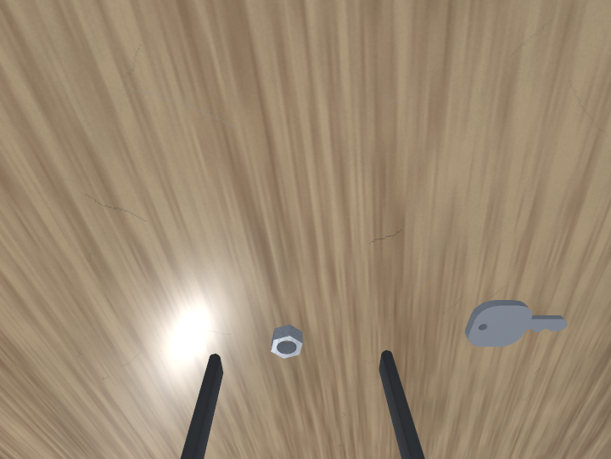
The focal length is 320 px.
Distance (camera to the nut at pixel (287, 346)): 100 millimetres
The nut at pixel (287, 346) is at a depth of 100 millimetres.
